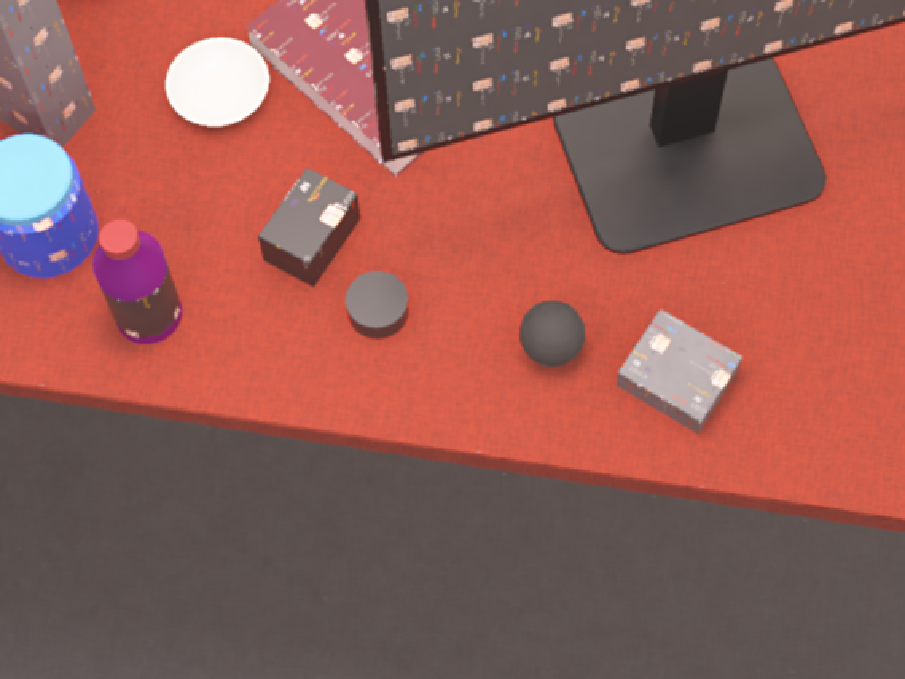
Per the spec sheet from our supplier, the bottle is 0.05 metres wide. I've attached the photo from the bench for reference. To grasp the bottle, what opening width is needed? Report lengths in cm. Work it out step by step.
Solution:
Real size ≈ 5.0 cm (your figure)
There's nothing to calculate: the width is 5.0 cm.
